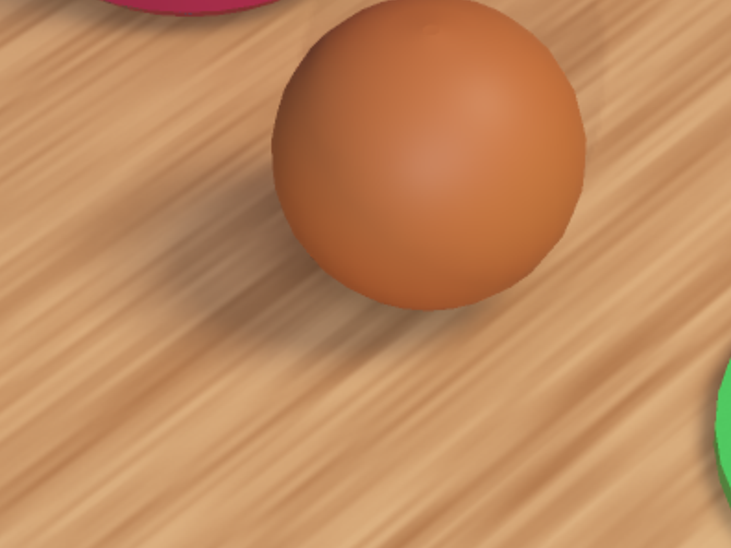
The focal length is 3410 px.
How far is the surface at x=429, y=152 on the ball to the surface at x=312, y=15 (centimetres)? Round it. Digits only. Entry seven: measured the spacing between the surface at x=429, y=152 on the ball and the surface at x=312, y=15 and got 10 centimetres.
10
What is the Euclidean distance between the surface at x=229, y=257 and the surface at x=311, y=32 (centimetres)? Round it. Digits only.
6
